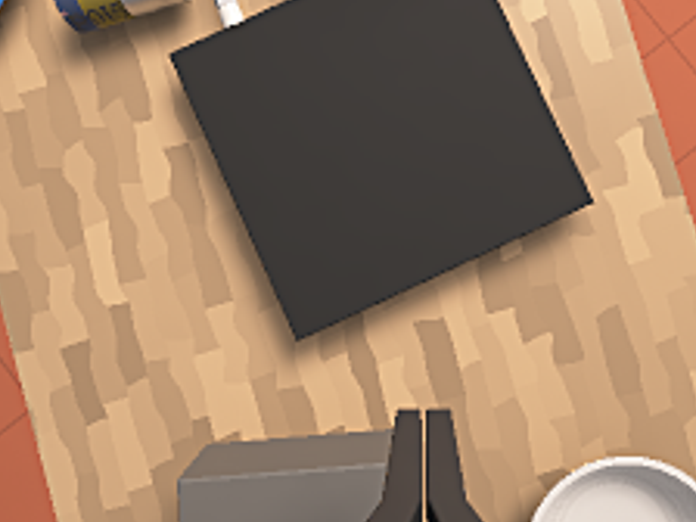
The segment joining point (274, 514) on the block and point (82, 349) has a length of 4.5 inches.
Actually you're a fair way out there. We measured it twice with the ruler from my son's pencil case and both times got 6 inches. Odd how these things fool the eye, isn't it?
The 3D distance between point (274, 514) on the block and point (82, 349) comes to 6 inches.
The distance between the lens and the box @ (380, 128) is 12.4 inches.
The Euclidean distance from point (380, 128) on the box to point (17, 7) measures 9.5 inches.
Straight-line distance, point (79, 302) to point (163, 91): 5.4 inches.
